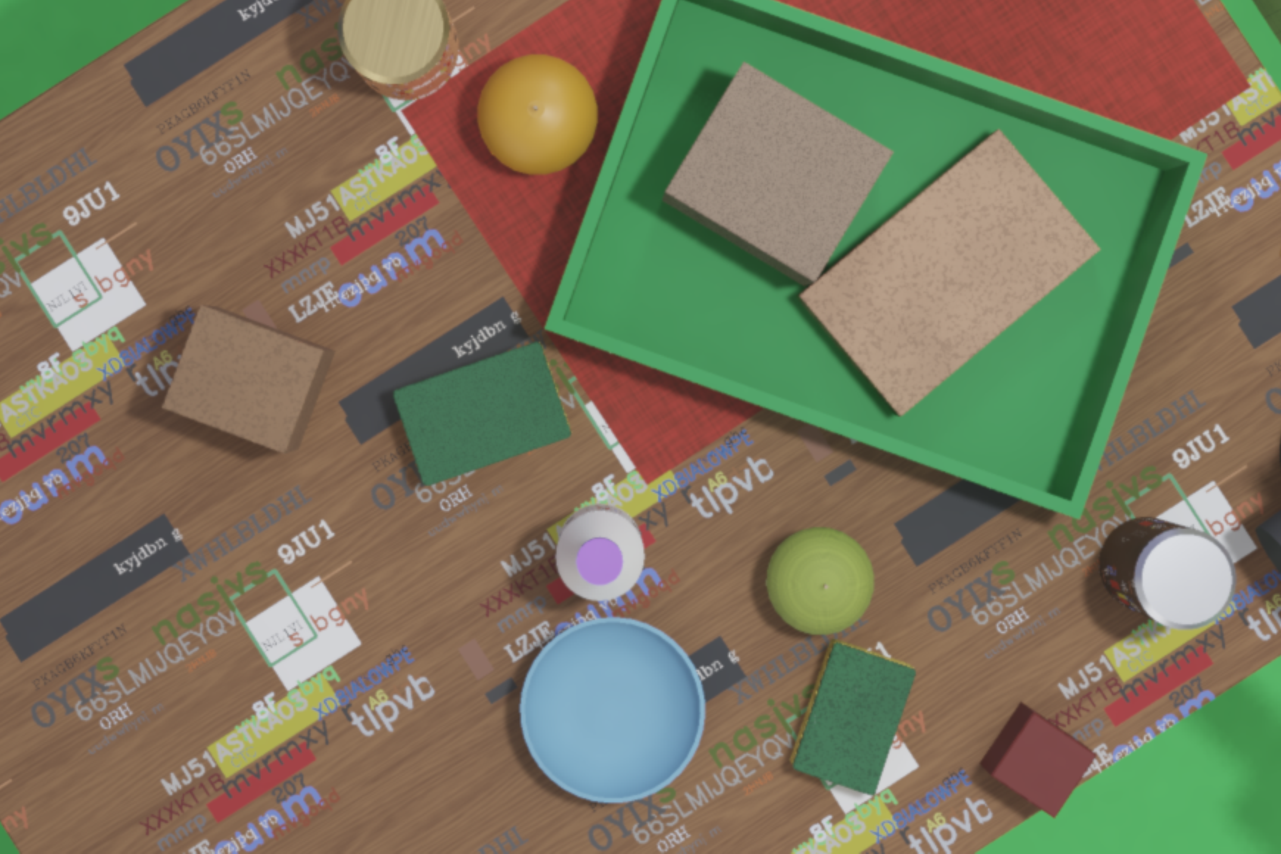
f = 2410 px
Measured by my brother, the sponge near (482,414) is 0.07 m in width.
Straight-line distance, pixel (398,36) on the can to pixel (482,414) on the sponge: 0.27 m.
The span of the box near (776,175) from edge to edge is 0.11 m.
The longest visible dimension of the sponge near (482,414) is 0.11 m.
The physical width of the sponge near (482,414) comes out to 0.07 m.
